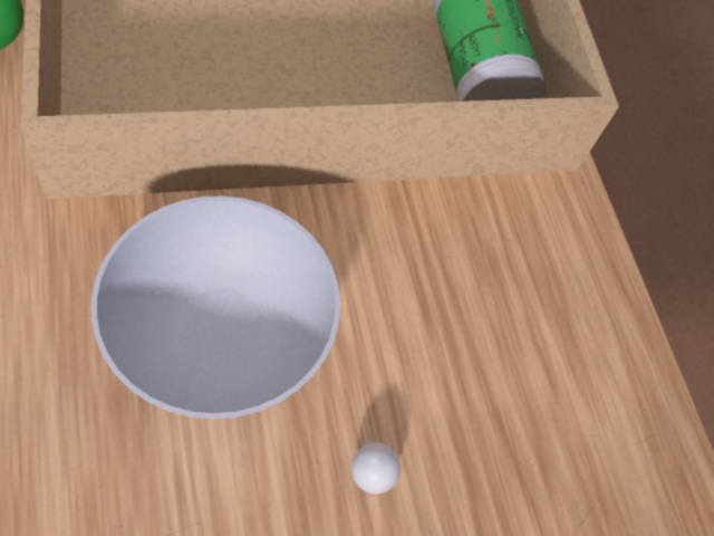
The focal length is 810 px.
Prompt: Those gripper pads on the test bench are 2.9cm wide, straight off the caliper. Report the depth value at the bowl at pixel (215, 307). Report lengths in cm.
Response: 51.2 centimetres

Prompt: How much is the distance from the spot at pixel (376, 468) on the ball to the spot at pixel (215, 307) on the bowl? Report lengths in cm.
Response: 14.5 centimetres

